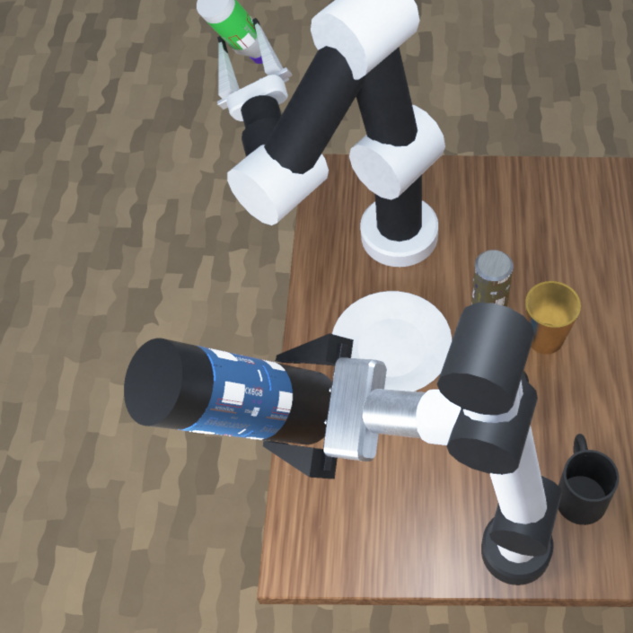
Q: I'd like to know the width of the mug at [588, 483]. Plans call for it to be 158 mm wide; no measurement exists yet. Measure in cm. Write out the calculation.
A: Distance from the camera ≈ 122.7 cm
Opposite edges: (562, 472), (614, 492)
Span in pixels = √((614 − 562)² + (492 − 472)²) = 56 px
Focal length ≈ 940 px
Physical span = distance from the camera × span in pixels / focal length = 122.7 × 56 / 940 = 7.3 cm
